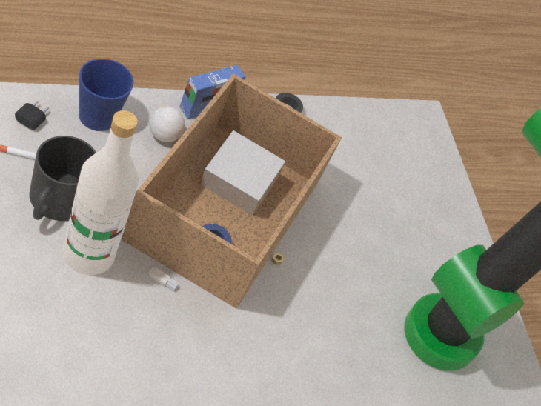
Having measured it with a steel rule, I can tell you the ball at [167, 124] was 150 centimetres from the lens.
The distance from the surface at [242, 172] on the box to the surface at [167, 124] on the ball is 13 centimetres.
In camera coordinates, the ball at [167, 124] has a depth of 150 centimetres.
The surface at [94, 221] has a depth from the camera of 128 centimetres.
